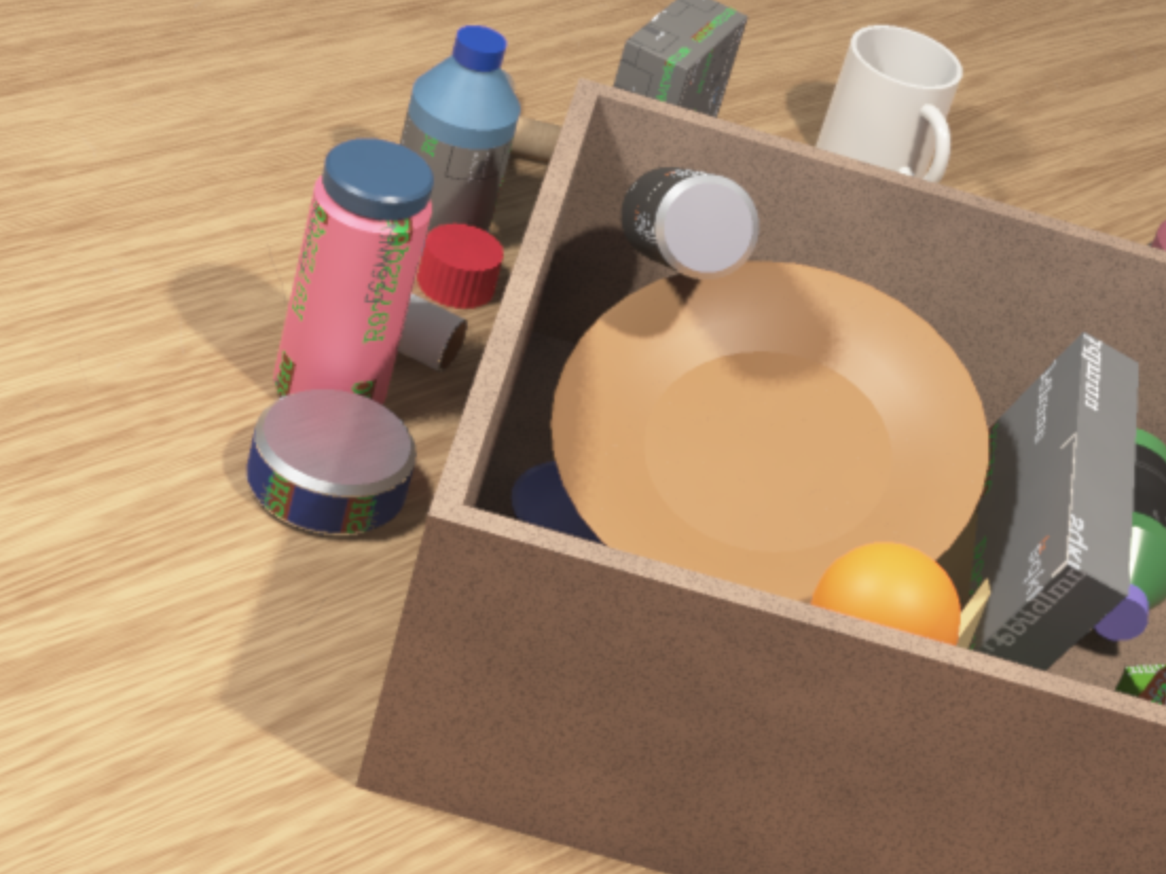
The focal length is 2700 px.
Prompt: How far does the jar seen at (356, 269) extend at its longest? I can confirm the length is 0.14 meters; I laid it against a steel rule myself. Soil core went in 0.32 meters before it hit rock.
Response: 0.14 meters

